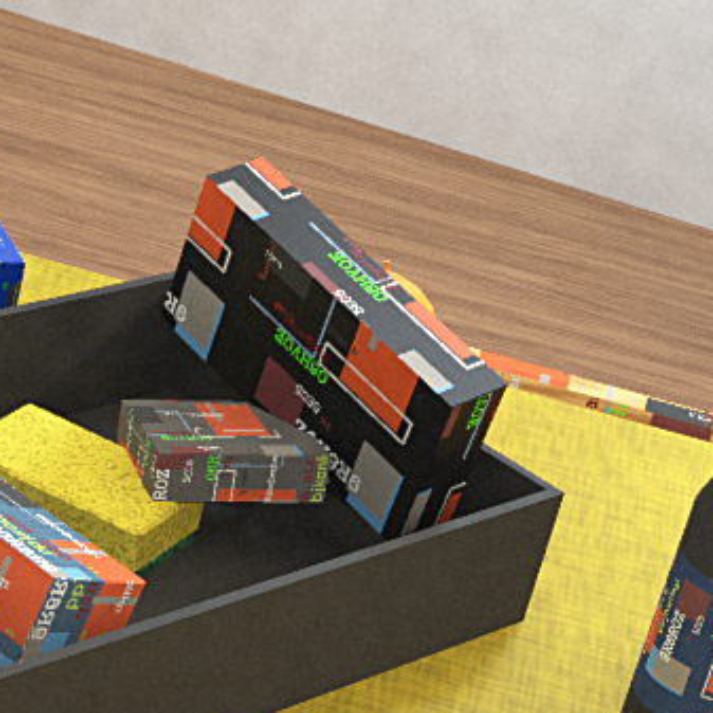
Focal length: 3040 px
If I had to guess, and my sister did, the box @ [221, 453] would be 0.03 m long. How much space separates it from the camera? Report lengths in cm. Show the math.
Actual size ~ 10.0 cm
Opposite edges: (125, 449), (326, 454)
Size in pixels = sqrt((326 - 125)**2 + (454 - 449)**2) = 201 px
Distance = focal length * actual size / size in pixels = 3040 * 10.0 / 201 = 151.2 cm
